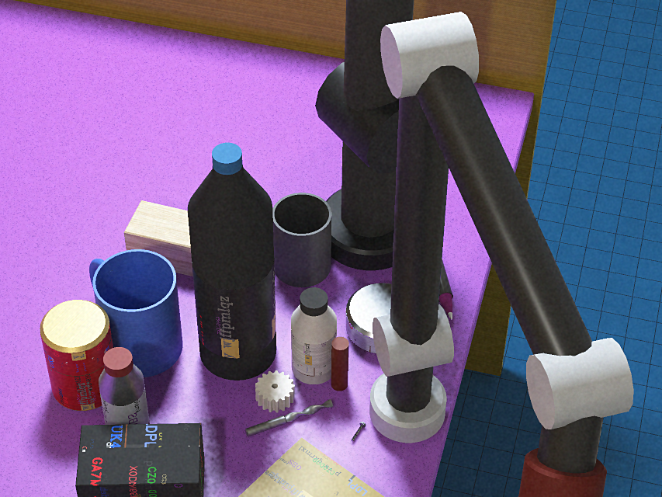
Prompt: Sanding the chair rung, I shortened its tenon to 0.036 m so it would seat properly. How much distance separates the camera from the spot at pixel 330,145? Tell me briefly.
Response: The depth of the spot at pixel 330,145 is 1.97 m.

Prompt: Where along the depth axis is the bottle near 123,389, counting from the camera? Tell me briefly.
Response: In camera coordinates, the bottle near 123,389 has a depth of 1.58 m.

